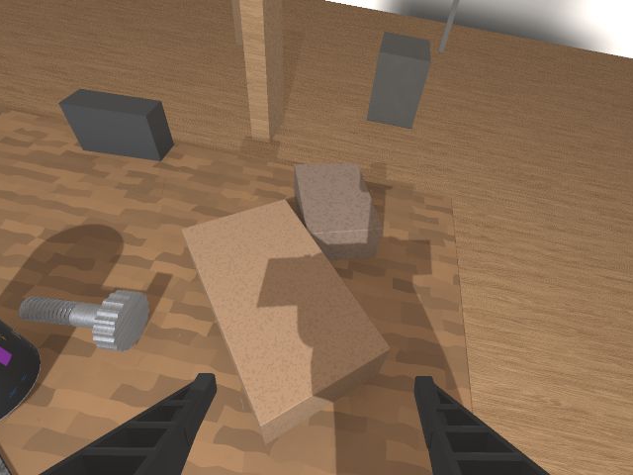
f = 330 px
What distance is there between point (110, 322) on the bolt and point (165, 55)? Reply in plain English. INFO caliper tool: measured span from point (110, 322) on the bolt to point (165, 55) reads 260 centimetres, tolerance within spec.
260 centimetres, as you mentioned.
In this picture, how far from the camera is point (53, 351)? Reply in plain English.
The camera is 29.1 centimetres from point (53, 351).
